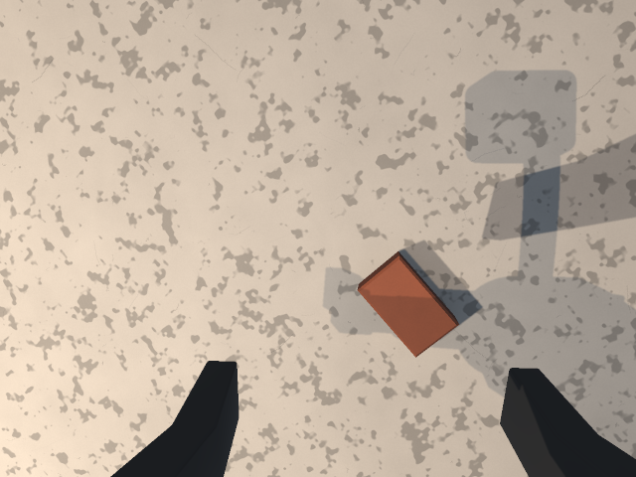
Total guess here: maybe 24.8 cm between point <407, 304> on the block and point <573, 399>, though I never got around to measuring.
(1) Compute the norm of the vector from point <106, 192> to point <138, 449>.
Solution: 16.1 cm
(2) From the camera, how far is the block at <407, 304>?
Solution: 22.8 cm
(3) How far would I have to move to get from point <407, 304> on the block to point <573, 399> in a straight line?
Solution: 10.6 cm
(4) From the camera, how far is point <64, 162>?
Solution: 26.3 cm
